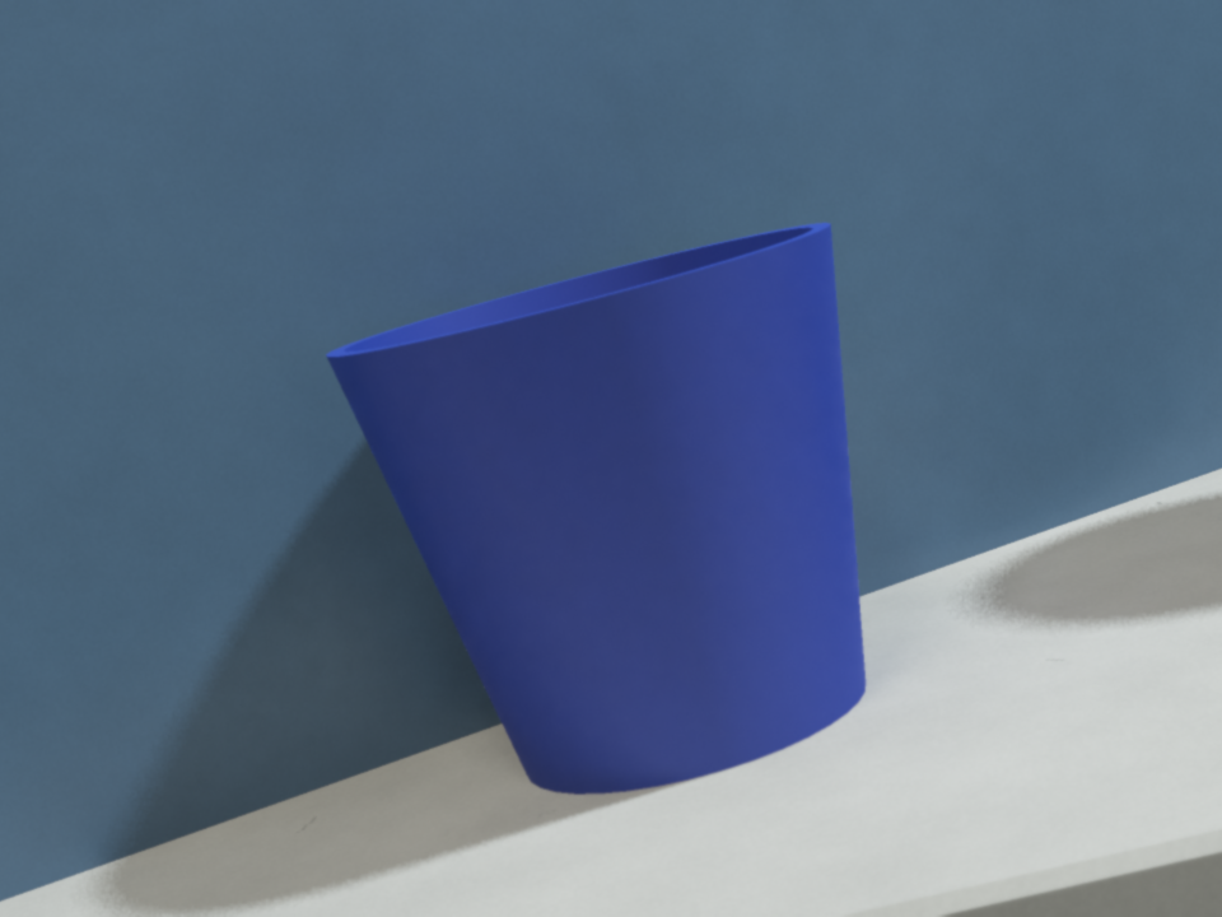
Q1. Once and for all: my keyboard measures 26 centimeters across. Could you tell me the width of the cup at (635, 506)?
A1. 6.9 centimeters

